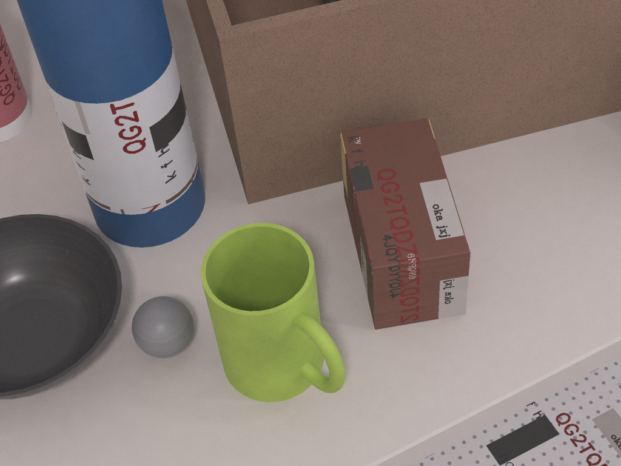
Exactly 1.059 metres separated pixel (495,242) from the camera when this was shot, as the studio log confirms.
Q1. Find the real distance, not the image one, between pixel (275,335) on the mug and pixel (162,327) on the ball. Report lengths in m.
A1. 0.126

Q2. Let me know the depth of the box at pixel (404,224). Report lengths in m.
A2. 0.958

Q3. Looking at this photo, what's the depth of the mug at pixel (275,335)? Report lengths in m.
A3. 0.888

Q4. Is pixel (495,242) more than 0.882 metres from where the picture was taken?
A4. yes

